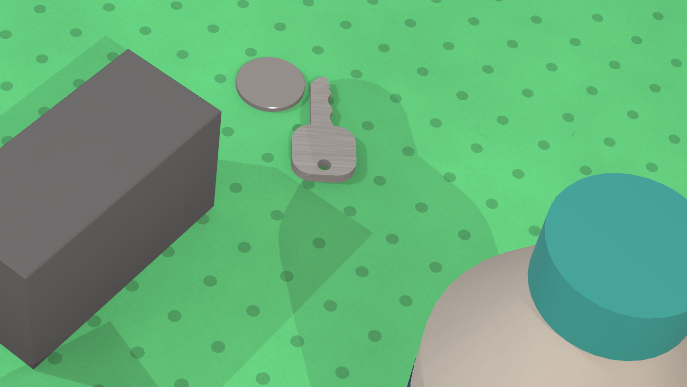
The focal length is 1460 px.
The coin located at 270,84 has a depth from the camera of 43.6 centimeters.
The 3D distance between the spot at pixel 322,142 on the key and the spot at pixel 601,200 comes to 18.2 centimeters.
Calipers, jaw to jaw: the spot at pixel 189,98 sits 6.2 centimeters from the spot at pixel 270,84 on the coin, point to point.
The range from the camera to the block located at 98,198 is 35.3 centimeters.
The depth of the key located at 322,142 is 42.2 centimeters.
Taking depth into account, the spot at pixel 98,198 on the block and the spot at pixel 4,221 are 2.3 centimeters apart.
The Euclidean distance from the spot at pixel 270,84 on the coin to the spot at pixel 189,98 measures 6.2 centimeters.
